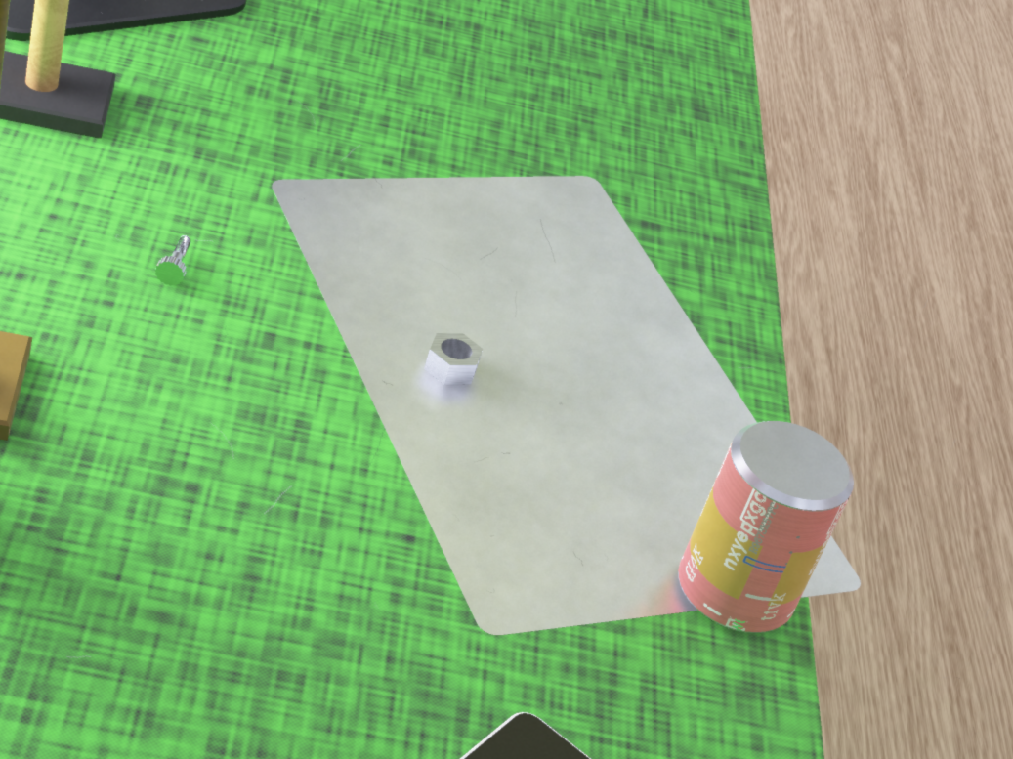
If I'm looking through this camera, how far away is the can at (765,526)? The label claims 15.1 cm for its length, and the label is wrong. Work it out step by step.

Physical size ≈ 12.7 cm
Endpoints: (716, 623), (810, 429)
Apparent size = √((810 − 716)² + (623 − 429)²) = 216 px
Focal length ≈ 1990 px
Distance from the camera = focal length × physical size / apparent size = 1990 × 12.7 / 216 = 117.0 cm
